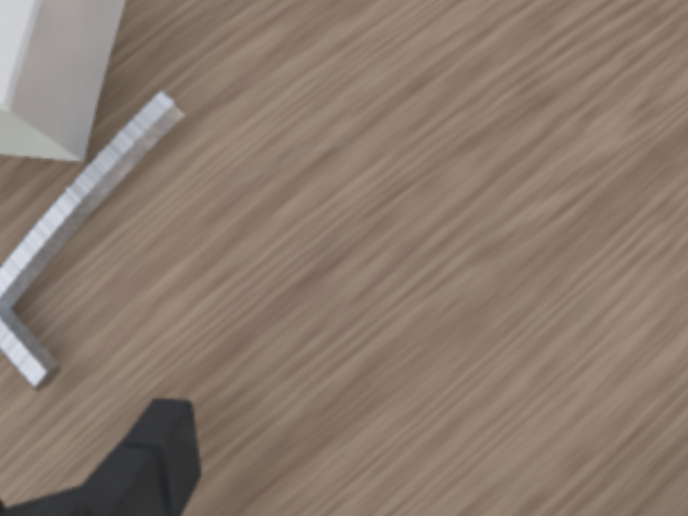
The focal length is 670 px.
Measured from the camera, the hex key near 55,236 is 121 millimetres away.
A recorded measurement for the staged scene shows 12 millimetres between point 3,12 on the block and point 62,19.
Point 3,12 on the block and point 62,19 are 12 millimetres apart.
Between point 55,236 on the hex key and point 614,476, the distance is 120 millimetres.
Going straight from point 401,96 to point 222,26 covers 40 millimetres.
